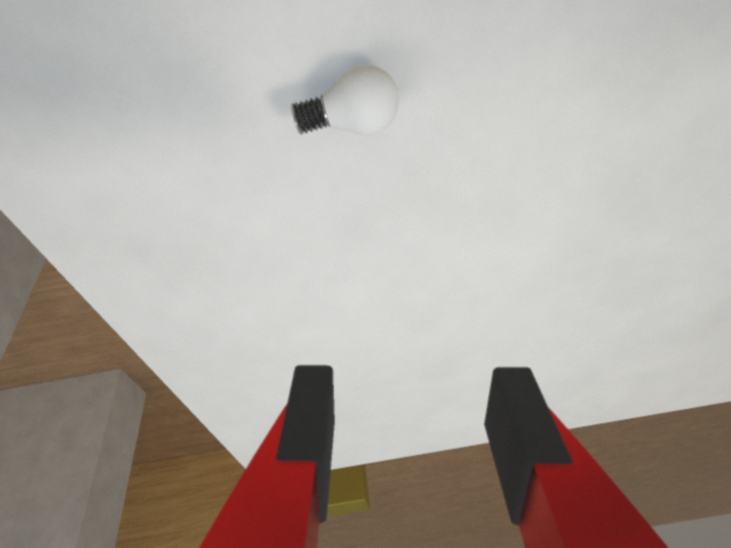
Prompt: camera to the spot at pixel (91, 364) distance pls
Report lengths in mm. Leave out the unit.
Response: 1373

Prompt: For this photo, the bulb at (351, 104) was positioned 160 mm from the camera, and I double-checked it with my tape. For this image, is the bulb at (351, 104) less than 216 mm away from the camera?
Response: yes

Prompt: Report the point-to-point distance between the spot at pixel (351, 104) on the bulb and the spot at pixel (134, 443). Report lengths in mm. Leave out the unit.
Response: 1461

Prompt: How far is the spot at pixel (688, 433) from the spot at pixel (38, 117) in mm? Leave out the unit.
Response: 2833

